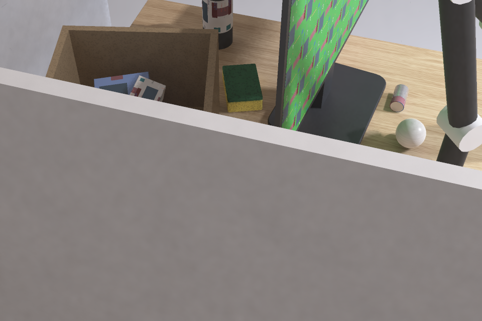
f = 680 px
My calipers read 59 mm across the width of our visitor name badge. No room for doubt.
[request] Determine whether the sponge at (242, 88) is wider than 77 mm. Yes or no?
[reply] no
